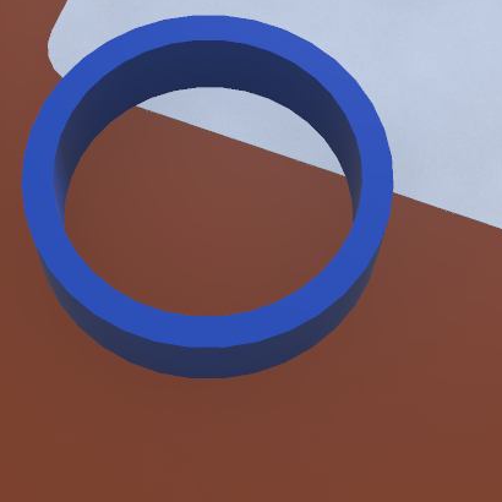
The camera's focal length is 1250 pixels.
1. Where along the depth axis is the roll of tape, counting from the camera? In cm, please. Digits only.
33
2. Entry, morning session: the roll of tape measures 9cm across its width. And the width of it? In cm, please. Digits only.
9
